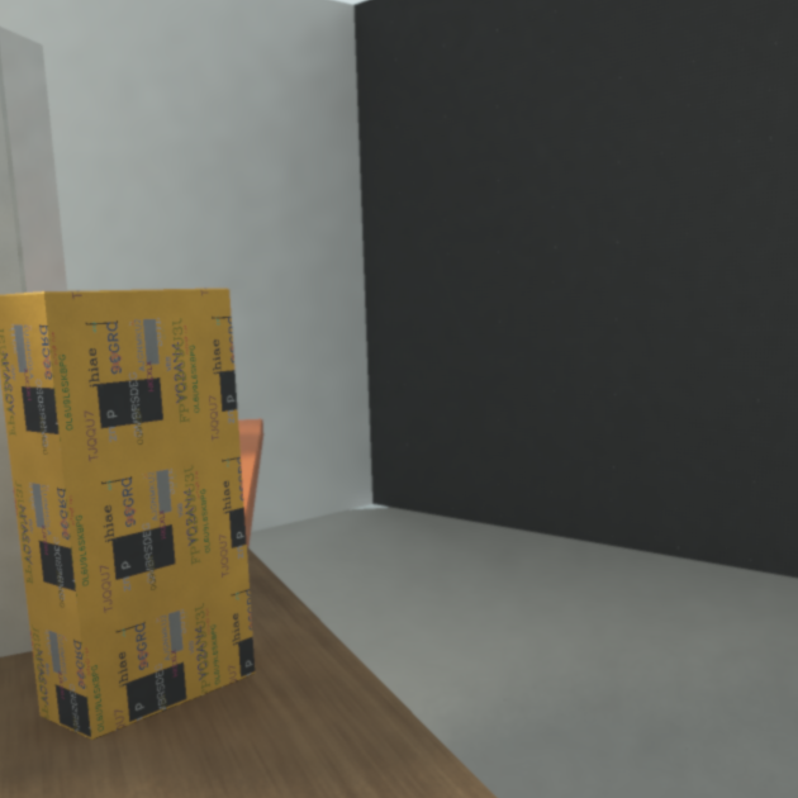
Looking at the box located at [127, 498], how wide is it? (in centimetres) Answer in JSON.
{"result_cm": 10}
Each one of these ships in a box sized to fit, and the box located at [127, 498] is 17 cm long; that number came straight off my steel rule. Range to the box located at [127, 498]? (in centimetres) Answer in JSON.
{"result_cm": 38}
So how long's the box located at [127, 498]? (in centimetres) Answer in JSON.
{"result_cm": 17}
